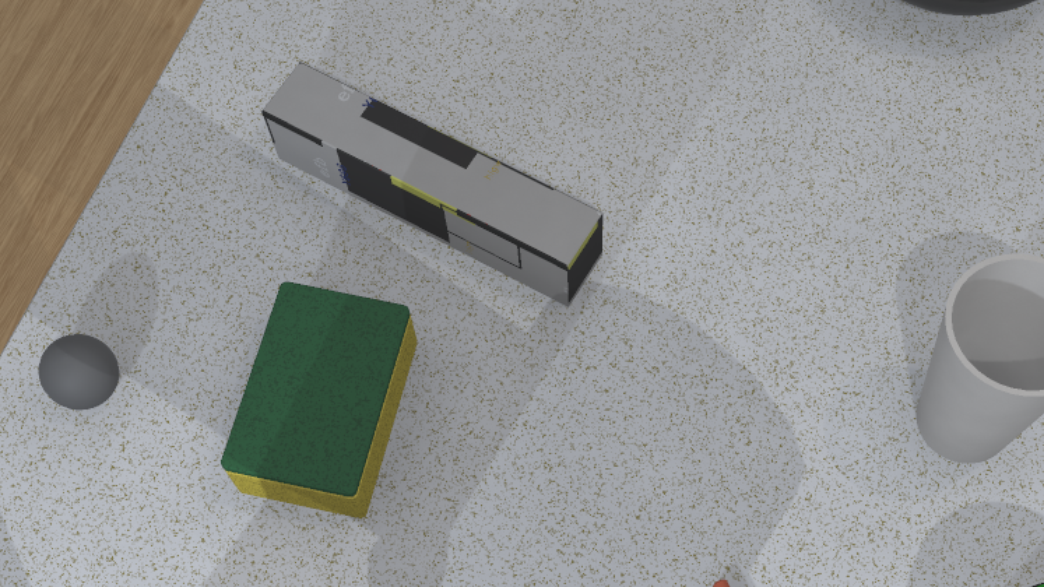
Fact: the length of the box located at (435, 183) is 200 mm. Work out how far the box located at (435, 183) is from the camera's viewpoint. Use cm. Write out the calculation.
Actual span ≈ 20.0 cm (given)
Edges: (270, 102), (595, 265)
Apparent span = sqrt((595 - 270)^2 + (265 - 102)^2) = 364 px
Focal length ≈ 1390 px
Depth = focal length * actual span / apparent span = 1390 * 20.0 / 364 = 76.4 cm
